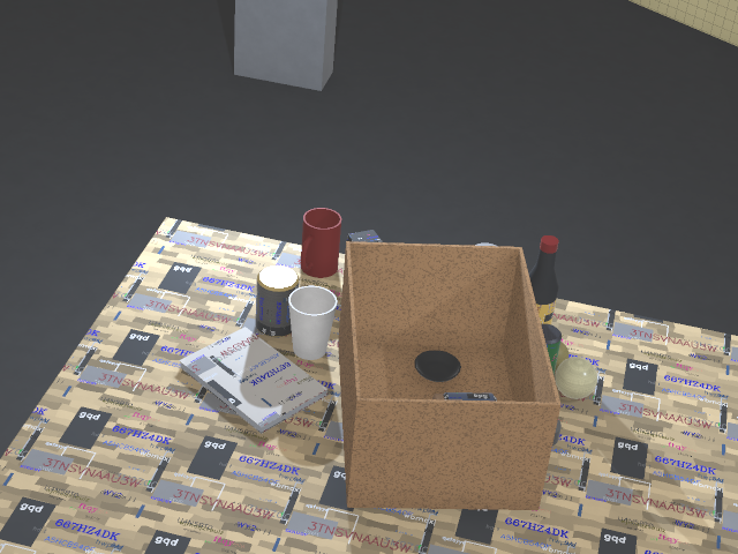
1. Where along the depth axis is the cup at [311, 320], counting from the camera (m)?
About 2.29 m.
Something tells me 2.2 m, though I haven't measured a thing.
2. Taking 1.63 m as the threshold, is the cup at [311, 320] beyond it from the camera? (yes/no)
Yes.
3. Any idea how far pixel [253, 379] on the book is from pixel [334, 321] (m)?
About 0.23 m.
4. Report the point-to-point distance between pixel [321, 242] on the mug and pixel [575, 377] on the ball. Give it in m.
About 0.54 m.
